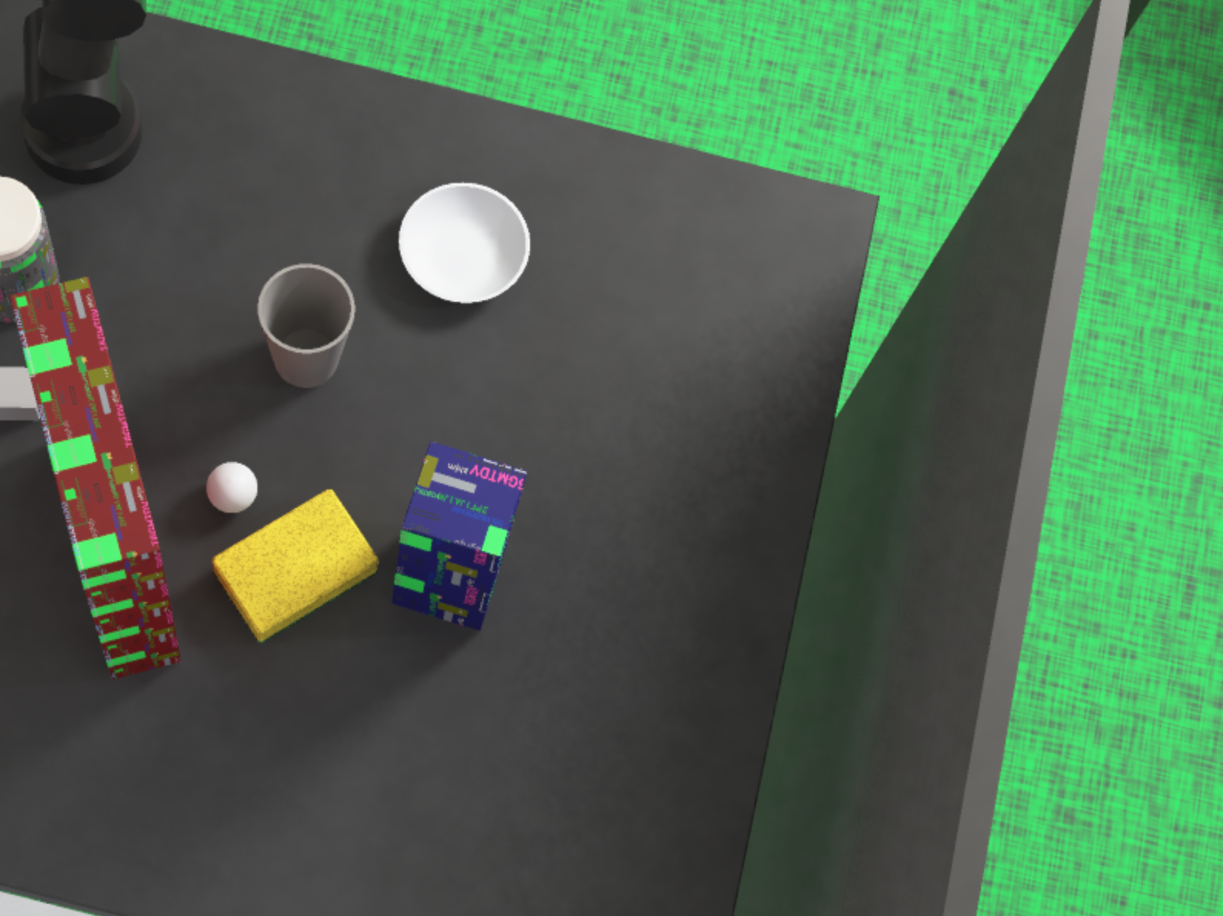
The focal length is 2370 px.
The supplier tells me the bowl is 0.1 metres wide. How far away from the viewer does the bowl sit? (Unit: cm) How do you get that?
True span ≈ 10.0 cm (as stated)
Edges: (399, 243), (529, 243)
Span in the image = 529 - 399 = 130 px
Distance from the camera = focal length · true span / span in the image = 2370 · 10.0 / 130 = 182.3 cm
